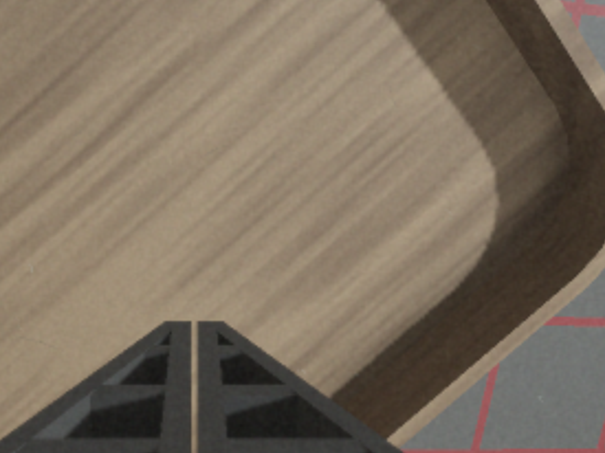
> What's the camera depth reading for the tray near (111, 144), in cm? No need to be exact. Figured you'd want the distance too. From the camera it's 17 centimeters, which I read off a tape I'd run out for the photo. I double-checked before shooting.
17 centimeters
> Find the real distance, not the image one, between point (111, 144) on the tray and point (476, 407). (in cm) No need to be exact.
12 centimeters
